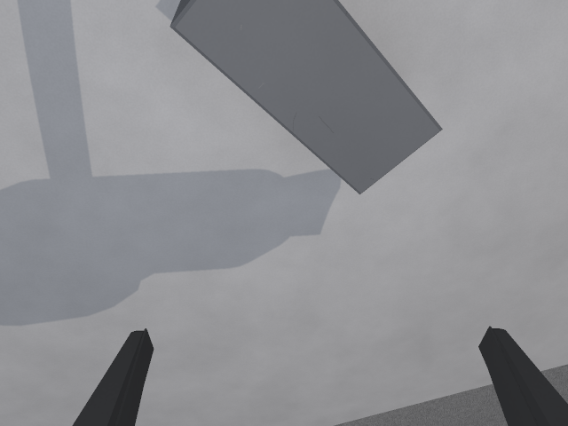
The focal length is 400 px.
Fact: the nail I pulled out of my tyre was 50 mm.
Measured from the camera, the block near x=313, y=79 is 132 mm away.
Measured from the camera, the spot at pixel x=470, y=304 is 295 mm away.
